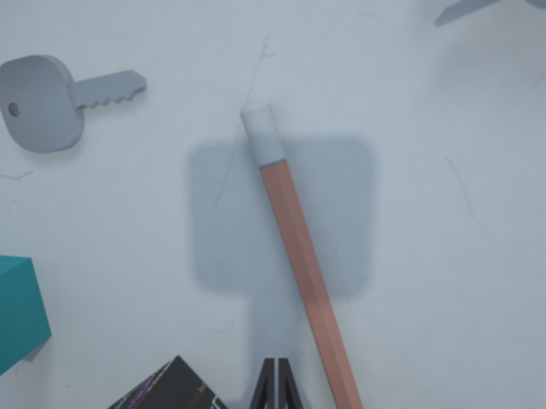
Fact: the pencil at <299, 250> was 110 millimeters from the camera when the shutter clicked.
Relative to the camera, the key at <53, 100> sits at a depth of 122 millimeters.
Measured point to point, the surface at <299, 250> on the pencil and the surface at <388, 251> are 21 millimeters apart.
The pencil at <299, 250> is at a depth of 110 millimeters.
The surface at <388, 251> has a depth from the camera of 111 millimeters.
